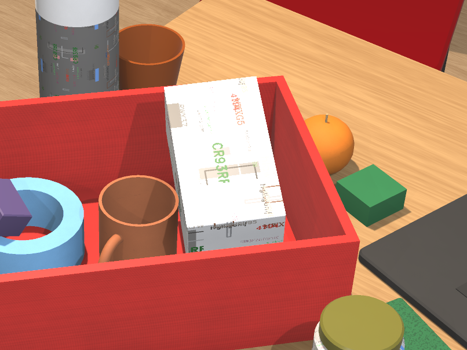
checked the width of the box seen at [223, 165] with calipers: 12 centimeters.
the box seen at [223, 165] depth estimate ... 146.9 centimeters.
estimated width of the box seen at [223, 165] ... 12 centimeters.
